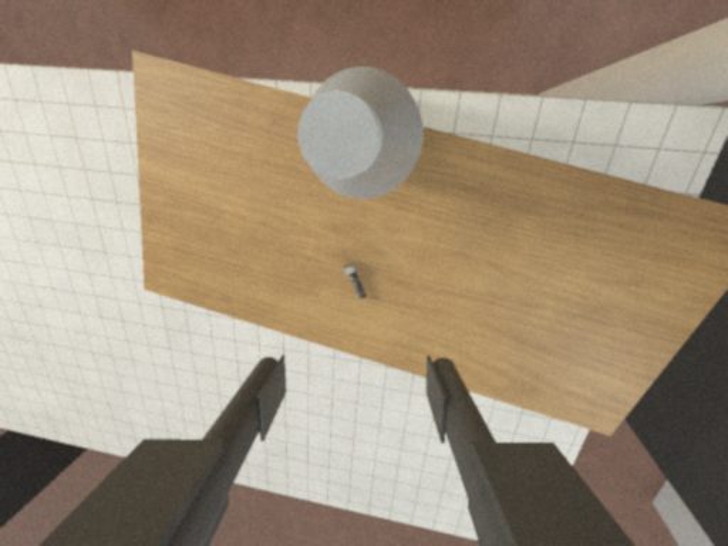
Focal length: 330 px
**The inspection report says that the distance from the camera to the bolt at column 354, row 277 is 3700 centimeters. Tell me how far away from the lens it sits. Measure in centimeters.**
3700 centimeters can't be right. It looks like about 30 centimeters.

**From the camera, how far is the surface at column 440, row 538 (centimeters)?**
about 183.5 centimeters

